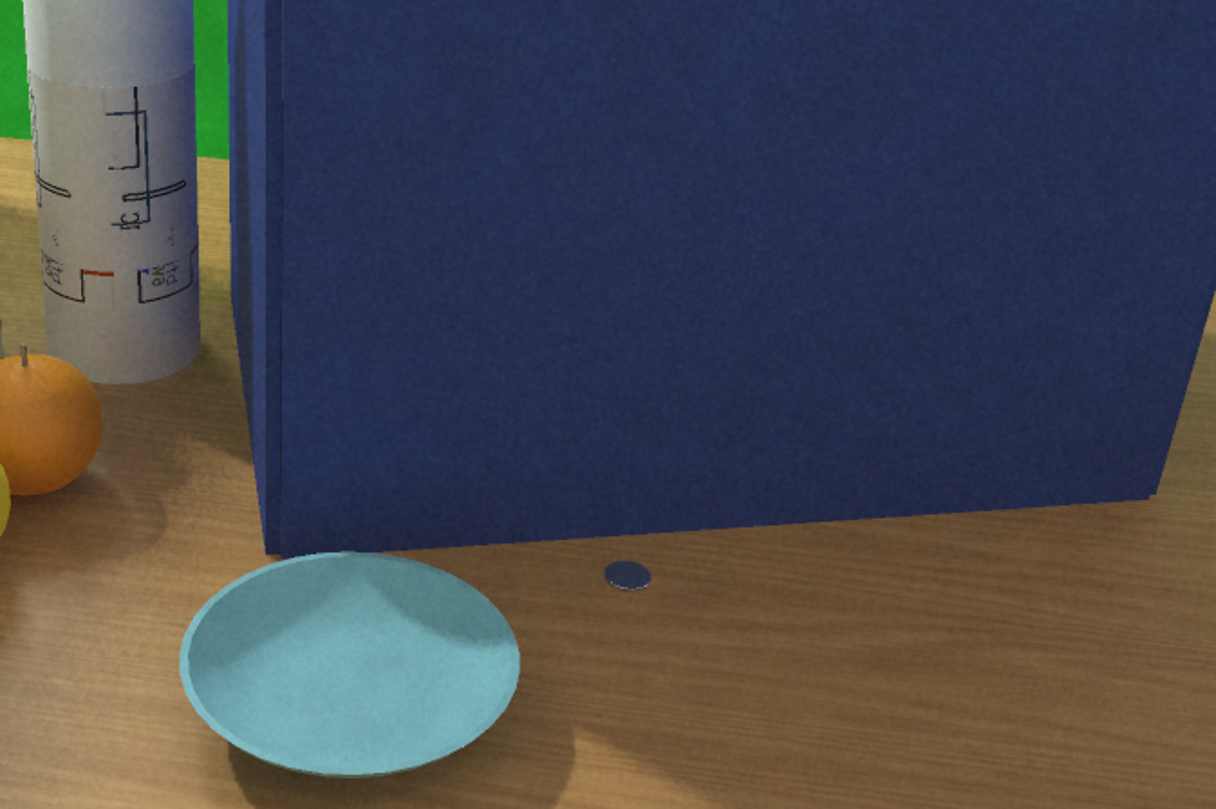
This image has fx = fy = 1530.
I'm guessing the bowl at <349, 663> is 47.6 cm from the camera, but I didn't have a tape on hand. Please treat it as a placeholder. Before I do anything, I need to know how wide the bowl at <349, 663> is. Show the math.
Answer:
Depth ≈ 53.0 cm
Endpoints: (179, 665), (519, 665)
Size in pixels = 519 - 179 = 340 px
True size = depth · size in pixels / focal length = 53.0 · 340 / 1530 = 11.8 cm
